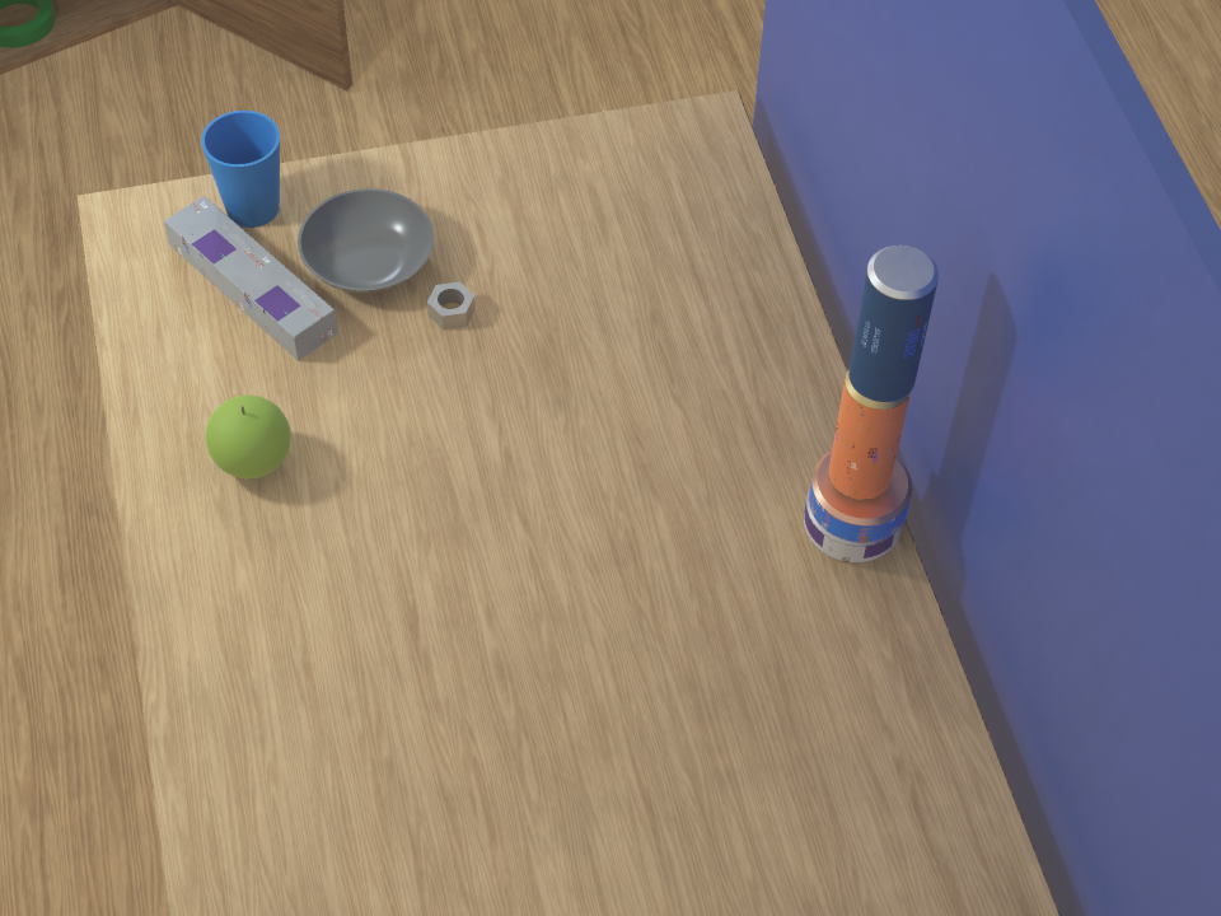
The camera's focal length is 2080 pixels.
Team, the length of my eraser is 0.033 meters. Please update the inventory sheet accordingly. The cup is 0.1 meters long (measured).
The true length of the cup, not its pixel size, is 0.1 meters.
